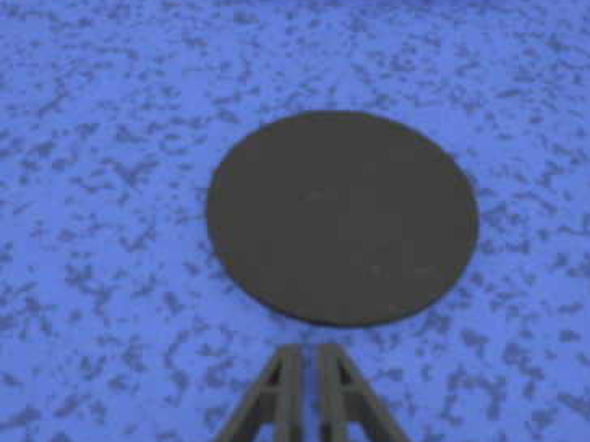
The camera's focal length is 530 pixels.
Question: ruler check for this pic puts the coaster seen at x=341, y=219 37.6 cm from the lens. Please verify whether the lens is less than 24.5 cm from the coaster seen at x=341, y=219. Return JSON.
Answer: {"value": false}

